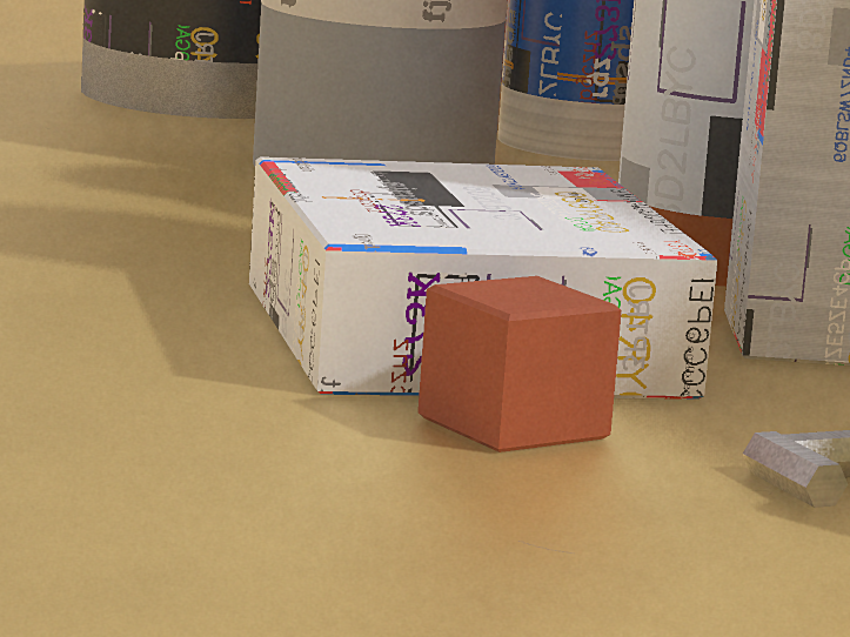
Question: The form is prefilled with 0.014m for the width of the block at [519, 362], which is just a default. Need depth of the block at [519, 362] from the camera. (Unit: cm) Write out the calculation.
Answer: Physical size ≈ 3.4 cm
Endpoints: (422, 357), (615, 371)
Size in pixels = √((615 − 422)² + (371 − 357)²) = 194 px
Focal length ≈ 3030 px
Distance = focal length × physical size ÷ size in pixels = 3030 × 3.4 ÷ 194 = 53.1 cm
